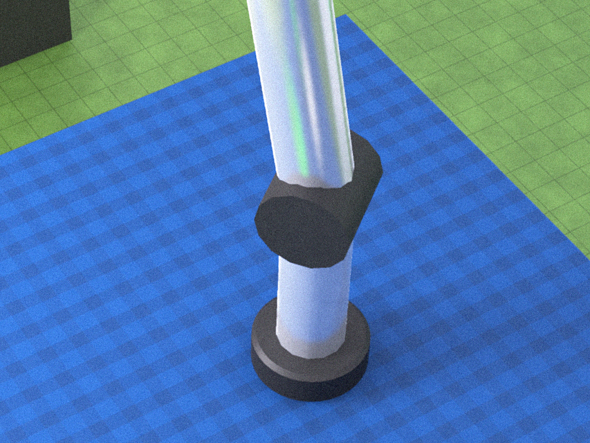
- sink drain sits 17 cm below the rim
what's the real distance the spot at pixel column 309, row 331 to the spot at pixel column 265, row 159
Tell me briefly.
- Just about 28 cm.
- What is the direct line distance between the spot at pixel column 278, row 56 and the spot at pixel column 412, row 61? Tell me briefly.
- Roughly 193 cm.
